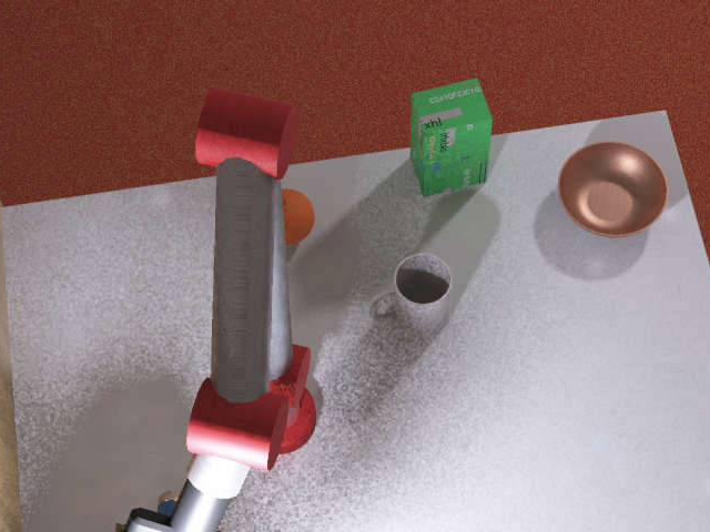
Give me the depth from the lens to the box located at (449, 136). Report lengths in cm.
219 cm
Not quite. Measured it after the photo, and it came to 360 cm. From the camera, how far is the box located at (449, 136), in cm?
360 cm
